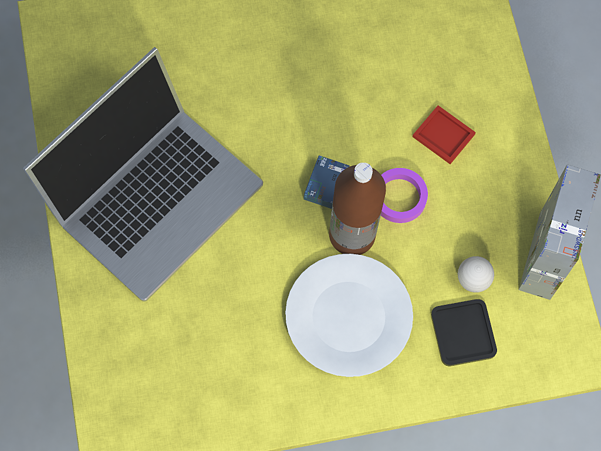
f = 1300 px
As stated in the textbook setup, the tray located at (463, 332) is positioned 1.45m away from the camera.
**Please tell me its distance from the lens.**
1.45m

